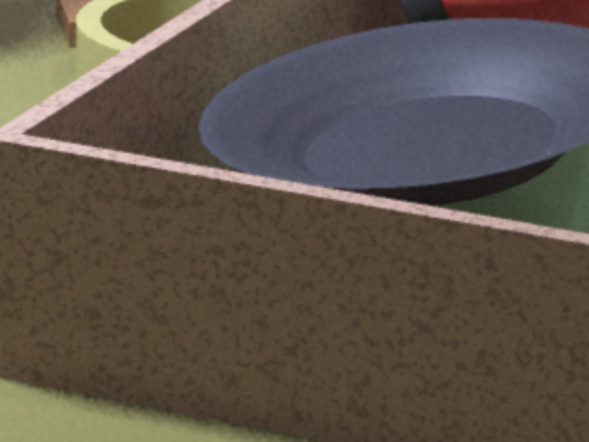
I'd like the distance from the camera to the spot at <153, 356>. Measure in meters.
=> Approx. 1.28 m.
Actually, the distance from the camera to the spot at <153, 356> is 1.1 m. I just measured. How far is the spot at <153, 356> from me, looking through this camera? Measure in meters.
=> 1.1 m.
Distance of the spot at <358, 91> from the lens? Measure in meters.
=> Approx. 1.19 m.
